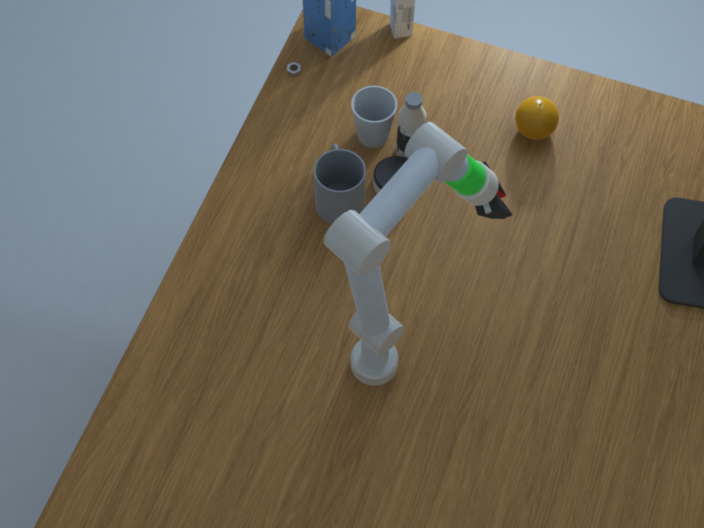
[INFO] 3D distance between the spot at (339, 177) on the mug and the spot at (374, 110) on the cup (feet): 0.5
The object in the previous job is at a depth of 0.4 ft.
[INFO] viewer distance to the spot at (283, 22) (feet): 10.1
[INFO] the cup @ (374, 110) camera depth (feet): 6.9
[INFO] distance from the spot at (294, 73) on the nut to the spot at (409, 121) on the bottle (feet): 1
